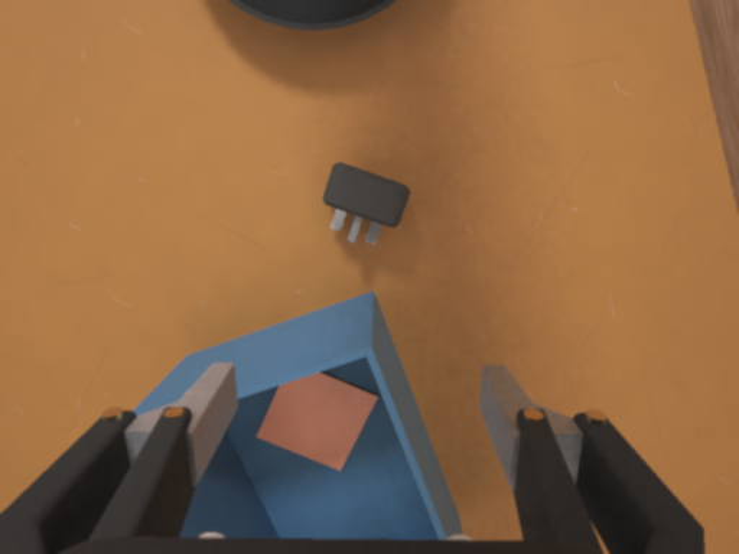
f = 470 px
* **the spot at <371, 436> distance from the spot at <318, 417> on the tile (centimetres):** 4
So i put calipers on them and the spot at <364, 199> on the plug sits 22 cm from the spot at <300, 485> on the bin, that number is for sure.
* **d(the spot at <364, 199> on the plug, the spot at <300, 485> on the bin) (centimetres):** 22
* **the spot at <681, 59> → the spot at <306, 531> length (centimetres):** 40
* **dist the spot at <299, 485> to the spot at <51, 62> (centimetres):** 32
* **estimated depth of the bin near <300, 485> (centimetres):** 35
